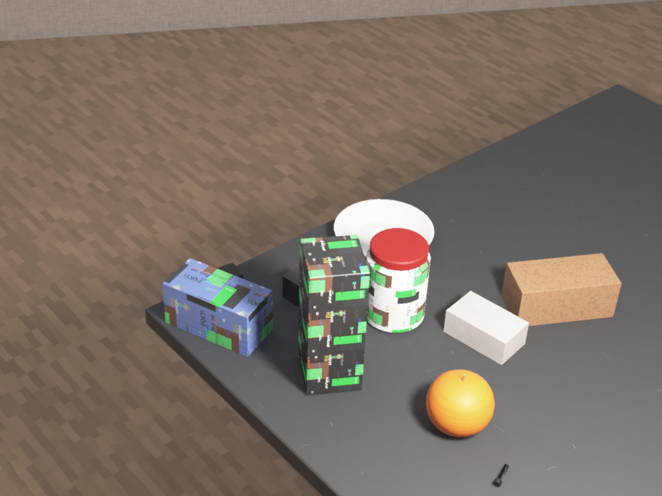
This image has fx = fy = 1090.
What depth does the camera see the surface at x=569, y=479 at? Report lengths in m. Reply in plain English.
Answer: The camera is 1.29 m from the surface at x=569, y=479.
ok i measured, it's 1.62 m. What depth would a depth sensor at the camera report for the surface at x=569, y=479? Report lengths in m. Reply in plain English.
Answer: That's 1.62 m.
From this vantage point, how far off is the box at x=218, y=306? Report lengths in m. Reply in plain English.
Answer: The camera is 1.77 m from the box at x=218, y=306.
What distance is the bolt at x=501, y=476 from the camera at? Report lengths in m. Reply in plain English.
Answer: The depth is 1.61 m.
